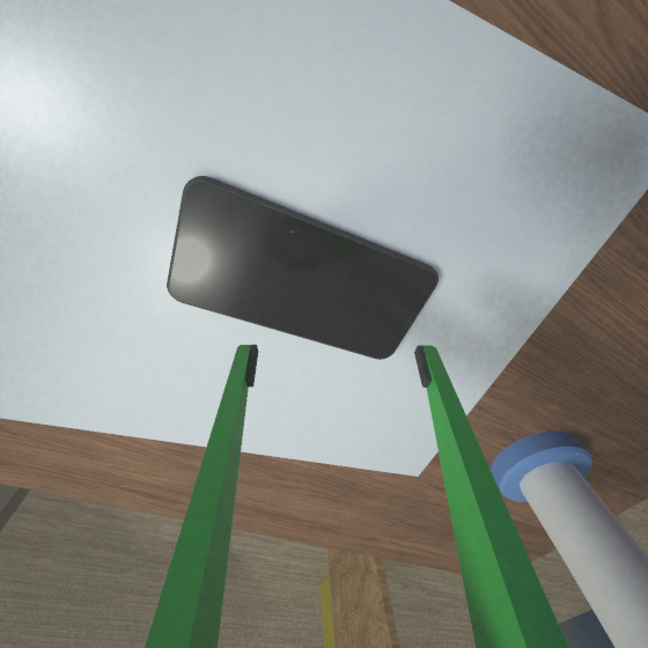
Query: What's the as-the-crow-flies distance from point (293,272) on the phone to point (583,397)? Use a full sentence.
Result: Measured in 3D, the distance from point (293,272) on the phone to point (583,397) is 0.284 metres.
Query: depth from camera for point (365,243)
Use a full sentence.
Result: The distance between the lens and point (365,243) is 0.183 metres.
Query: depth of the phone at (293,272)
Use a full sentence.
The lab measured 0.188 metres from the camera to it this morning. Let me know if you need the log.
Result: Relative to the camera, the phone at (293,272) sits at a depth of 0.188 metres.
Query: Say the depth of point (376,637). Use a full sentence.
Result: The distance from the camera to point (376,637) is 1.184 metres.
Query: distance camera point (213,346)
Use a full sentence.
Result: Relative to the camera, point (213,346) sits at a depth of 0.221 metres.
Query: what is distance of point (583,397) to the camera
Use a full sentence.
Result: Point (583,397) is at a depth of 0.282 metres.
